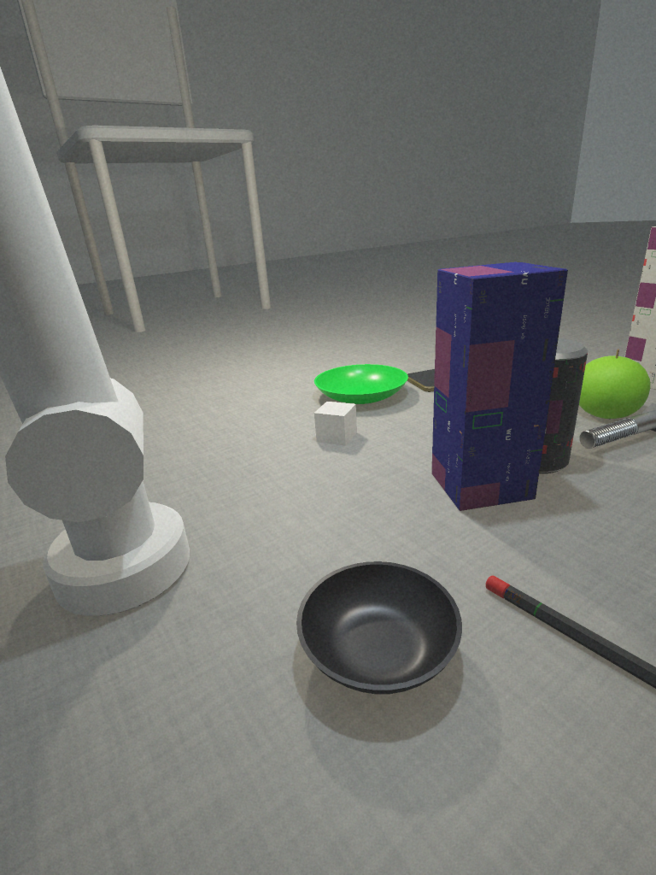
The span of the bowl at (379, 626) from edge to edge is 3.8 inches.
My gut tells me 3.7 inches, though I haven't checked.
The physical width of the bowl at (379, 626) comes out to 3.8 inches.
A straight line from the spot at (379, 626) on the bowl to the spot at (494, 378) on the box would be 8.1 inches long.
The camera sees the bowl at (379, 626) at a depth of 12 inches.
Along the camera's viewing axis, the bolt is 19.6 inches out.
